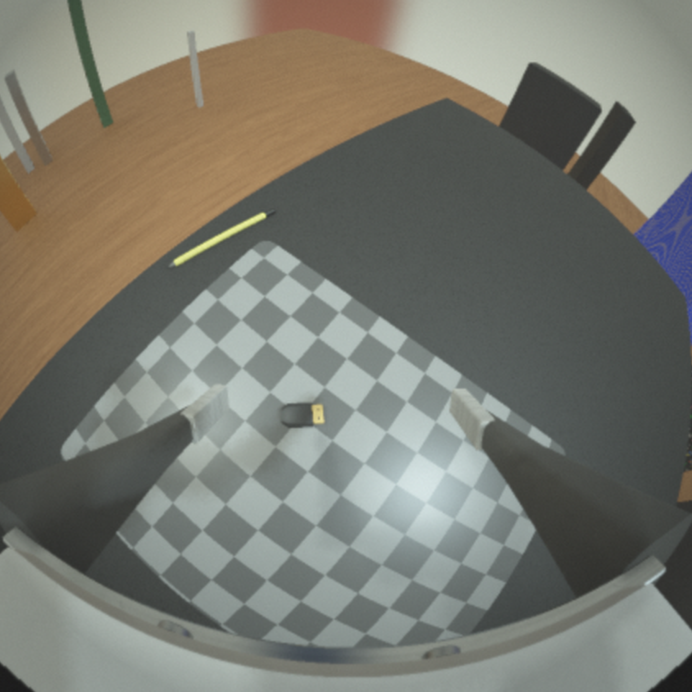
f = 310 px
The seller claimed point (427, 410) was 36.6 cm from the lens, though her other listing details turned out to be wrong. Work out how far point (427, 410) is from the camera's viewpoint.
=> 28 cm
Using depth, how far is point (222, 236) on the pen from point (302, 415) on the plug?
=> 21.4 cm
